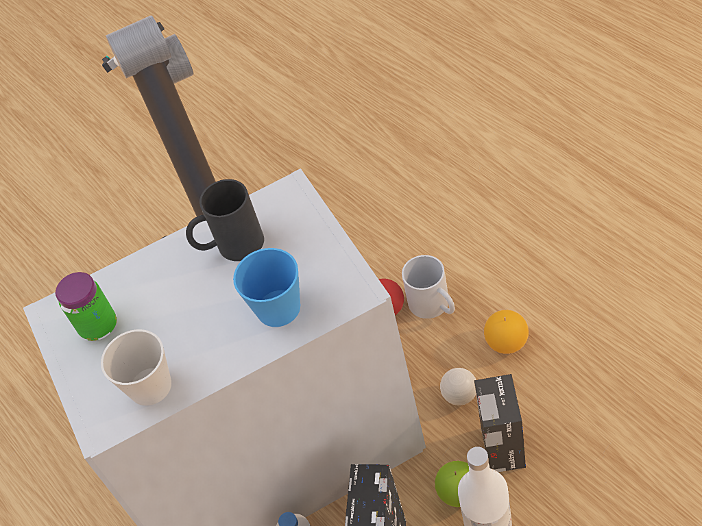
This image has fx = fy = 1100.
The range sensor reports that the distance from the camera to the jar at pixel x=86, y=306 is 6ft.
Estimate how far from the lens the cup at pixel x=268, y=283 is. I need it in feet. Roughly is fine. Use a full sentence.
The distance between the lens and the cup at pixel x=268, y=283 is 6ft.
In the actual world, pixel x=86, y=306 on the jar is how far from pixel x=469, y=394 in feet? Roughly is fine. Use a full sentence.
A straight line from pixel x=86, y=306 on the jar to pixel x=469, y=394 would be 3ft long.
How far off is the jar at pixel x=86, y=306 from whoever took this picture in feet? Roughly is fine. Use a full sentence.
Measured from the camera, the jar at pixel x=86, y=306 is 6ft away.
